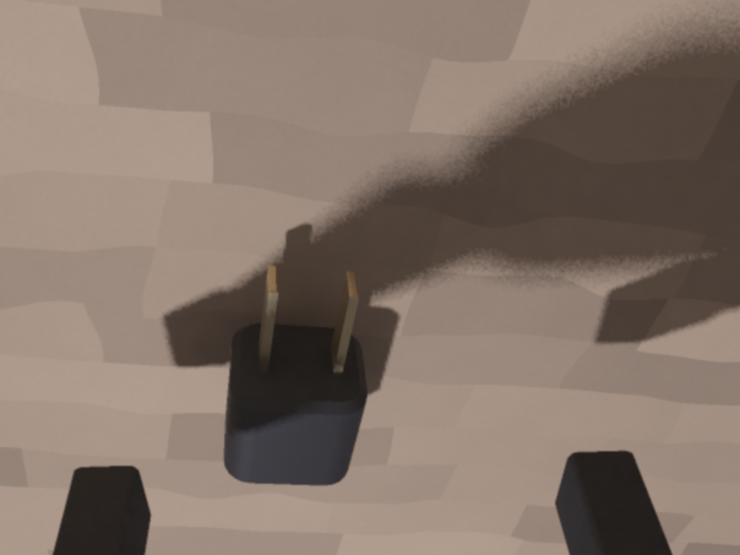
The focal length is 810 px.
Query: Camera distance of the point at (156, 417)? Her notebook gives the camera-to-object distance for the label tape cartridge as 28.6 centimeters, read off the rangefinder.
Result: Roughly 16.2 centimeters
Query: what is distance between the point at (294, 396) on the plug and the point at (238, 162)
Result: Roughly 4 centimeters
